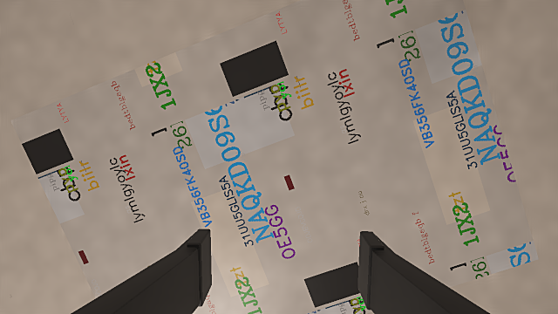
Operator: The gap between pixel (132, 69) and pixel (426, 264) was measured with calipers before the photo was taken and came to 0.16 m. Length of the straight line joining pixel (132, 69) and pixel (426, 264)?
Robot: 0.16 m
